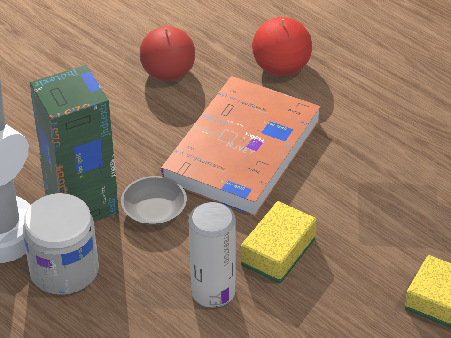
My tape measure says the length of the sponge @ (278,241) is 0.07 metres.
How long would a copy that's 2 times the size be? 0.14 metres
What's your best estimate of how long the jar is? 0.09 metres
